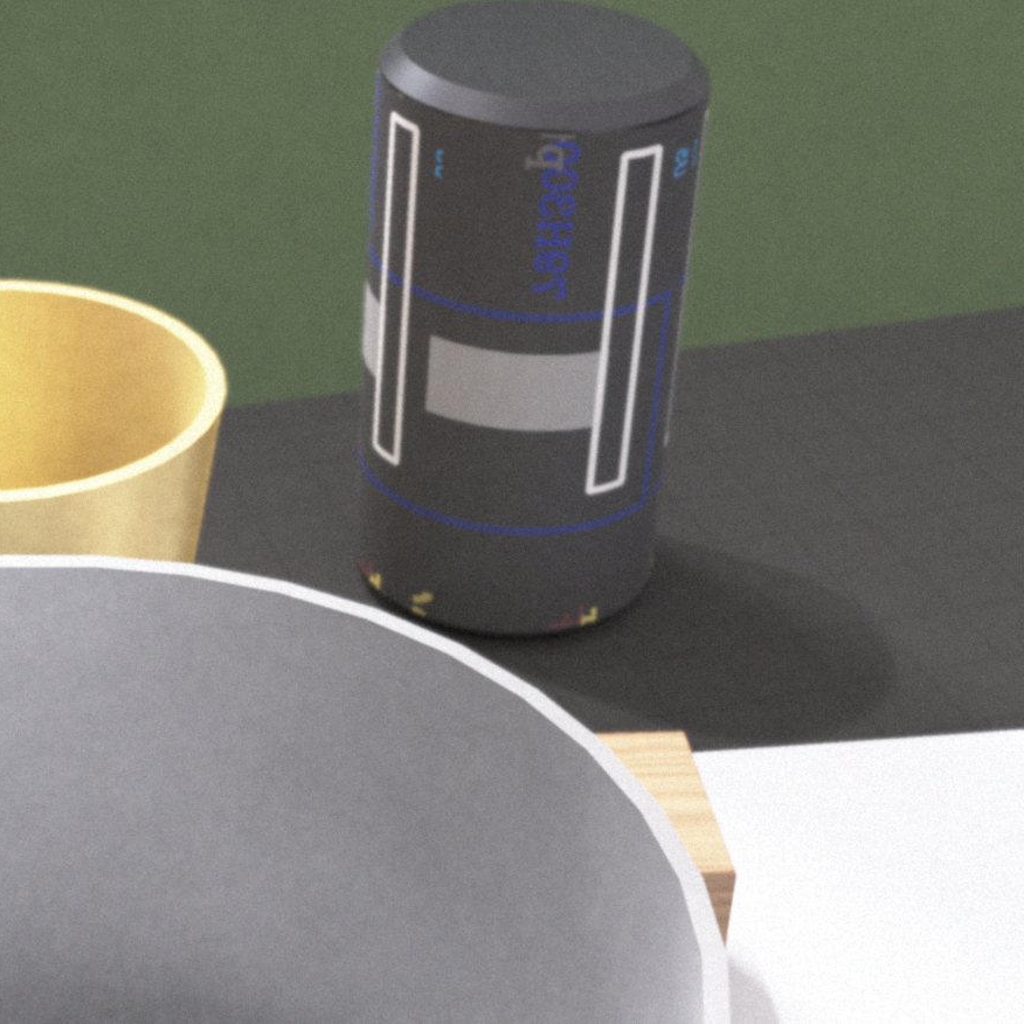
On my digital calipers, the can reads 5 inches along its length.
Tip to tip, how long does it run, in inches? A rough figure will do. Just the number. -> 5
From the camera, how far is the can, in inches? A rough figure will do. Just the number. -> 18
